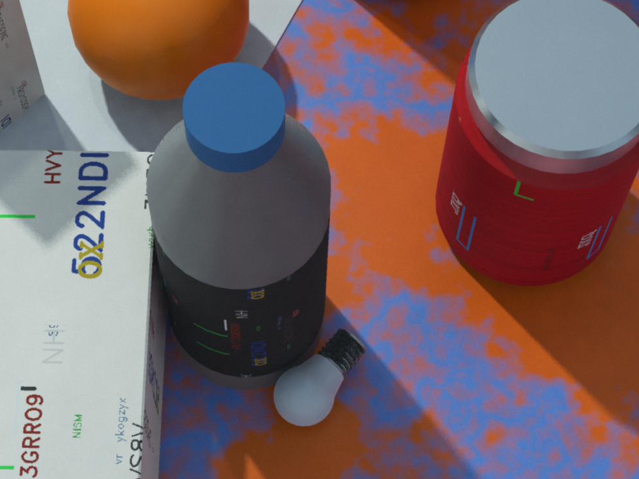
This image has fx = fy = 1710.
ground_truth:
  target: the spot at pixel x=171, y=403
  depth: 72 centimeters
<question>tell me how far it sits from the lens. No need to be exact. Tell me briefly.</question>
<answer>The depth at the spot at pixel x=171, y=403 is 72 centimeters.</answer>
